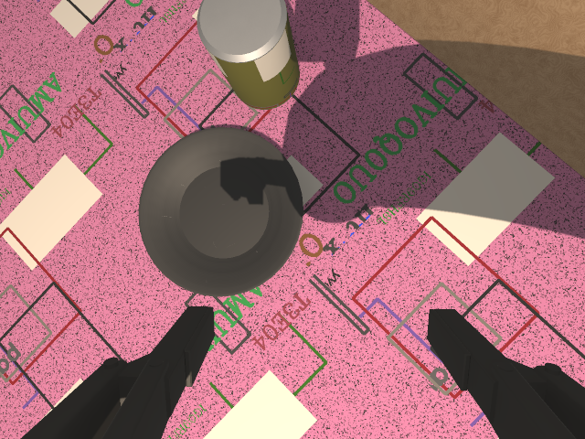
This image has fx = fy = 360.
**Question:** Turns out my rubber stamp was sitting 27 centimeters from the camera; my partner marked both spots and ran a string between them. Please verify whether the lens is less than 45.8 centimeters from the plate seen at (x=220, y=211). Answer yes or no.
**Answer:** Yes

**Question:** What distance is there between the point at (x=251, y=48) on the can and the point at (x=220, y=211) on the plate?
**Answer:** About 16.8 centimeters

